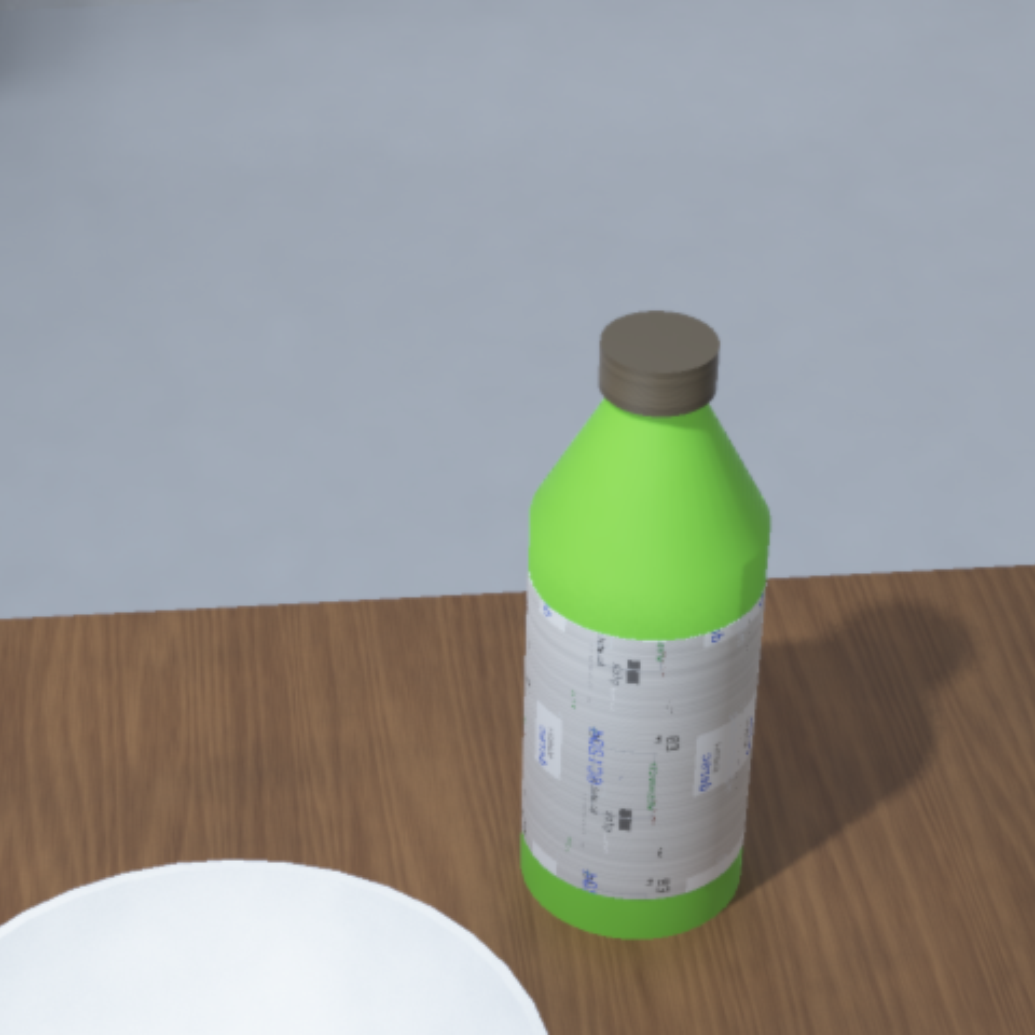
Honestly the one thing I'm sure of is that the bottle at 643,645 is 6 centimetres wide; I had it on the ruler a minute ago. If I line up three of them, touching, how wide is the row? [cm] 18 centimetres
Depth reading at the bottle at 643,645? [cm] 68.9 centimetres
